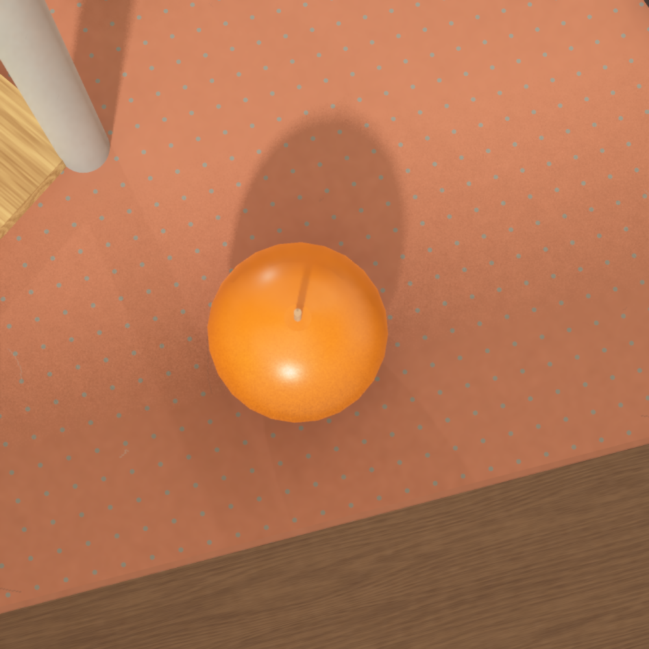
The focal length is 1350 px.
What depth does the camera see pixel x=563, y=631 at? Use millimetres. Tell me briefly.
Seen from the camera, pixel x=563, y=631 lies at a depth of 1222 mm.
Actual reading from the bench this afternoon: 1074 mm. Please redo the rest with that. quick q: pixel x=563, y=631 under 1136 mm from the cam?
Yes
